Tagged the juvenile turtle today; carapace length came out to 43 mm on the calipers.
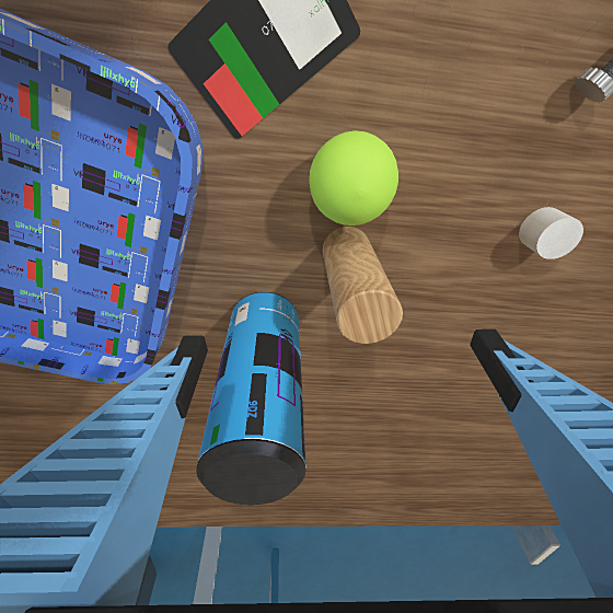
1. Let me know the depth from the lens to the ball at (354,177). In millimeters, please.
169
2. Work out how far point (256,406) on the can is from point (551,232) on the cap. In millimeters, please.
214
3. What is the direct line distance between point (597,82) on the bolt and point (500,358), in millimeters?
180
